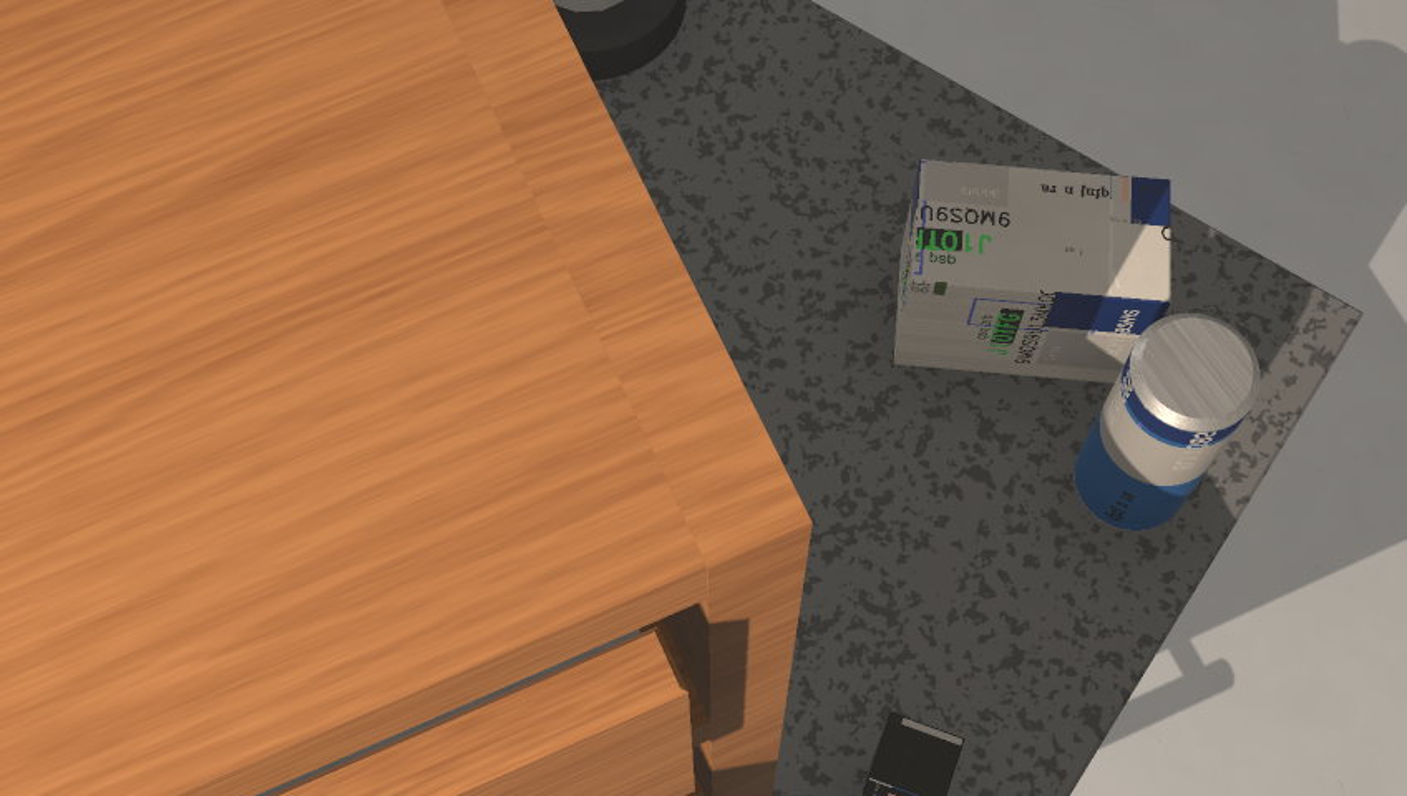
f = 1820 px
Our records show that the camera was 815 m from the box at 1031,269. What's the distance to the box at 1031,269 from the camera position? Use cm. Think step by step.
815 m can't be right, so I'll go by the picture.
Physical span ≈ 11.9 cm
Endpoints: (902, 261), (1169, 283)
Apparent span = √((1169 − 902)² + (283 − 261)²) = 268 px
Depth = focal length × physical span ÷ apparent span = 1820 × 11.9 ÷ 268 = 80.8 cm
